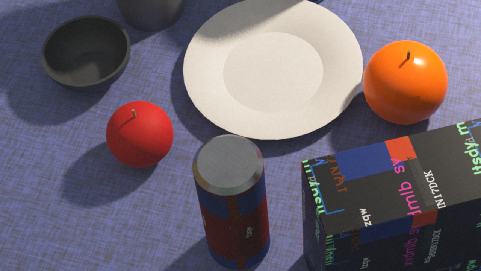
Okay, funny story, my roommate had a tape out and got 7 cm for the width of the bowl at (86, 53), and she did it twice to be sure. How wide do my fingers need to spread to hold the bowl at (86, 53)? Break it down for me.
Actual size ≈ 7.0 cm (your figure)
Answer: 7.0 cm
